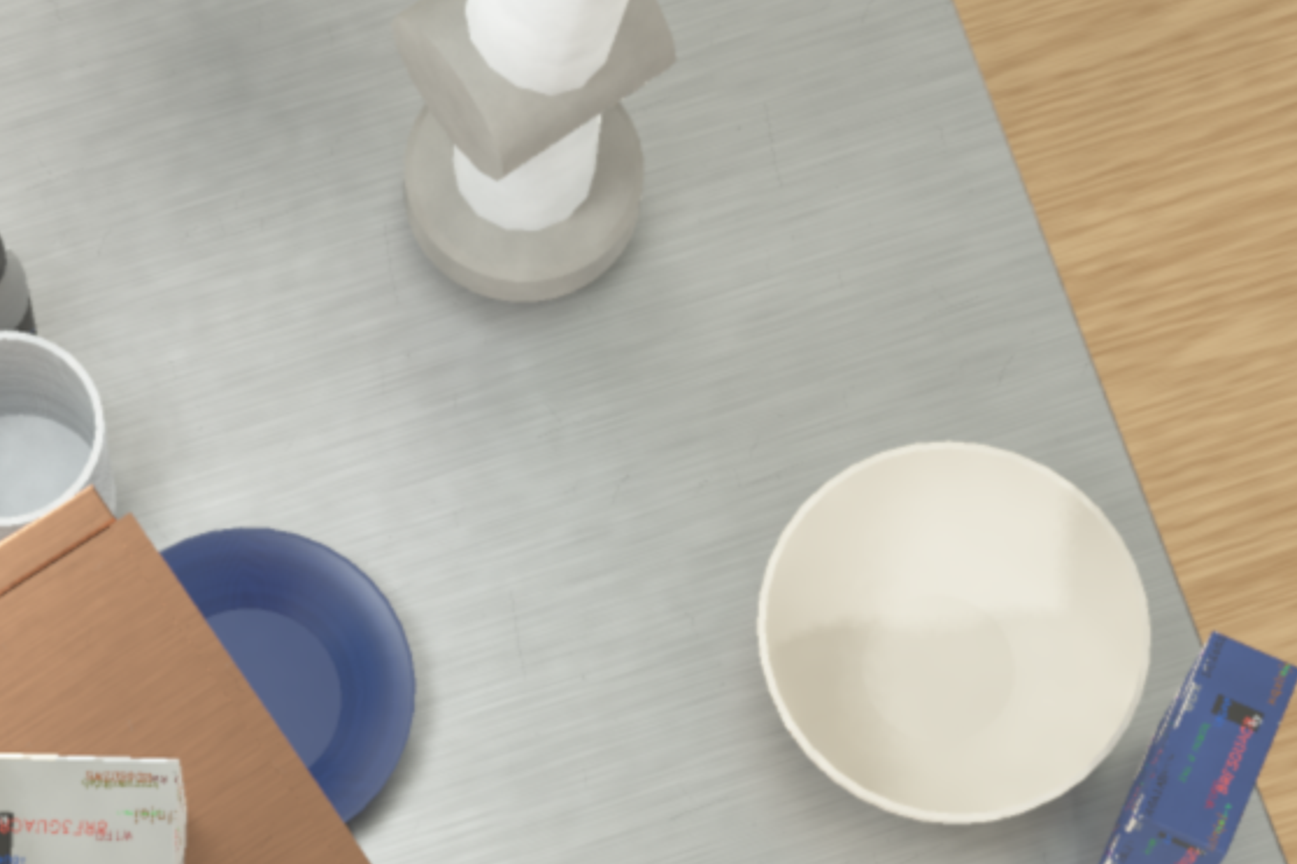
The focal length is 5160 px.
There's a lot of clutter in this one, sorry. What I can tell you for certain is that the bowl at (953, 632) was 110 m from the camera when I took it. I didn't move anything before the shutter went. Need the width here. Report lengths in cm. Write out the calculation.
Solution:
110 m can't be right, so I'll go by the picture.
Depth ≈ 216.1 cm
Edges: (814, 493), (1091, 770)
Size in pixels = sqrt((1091 - 814)^2 + (770 - 493)^2) = 392 px
True size = depth * size in pixels / focal length = 216.1 * 392 / 5160 = 16.4 cm
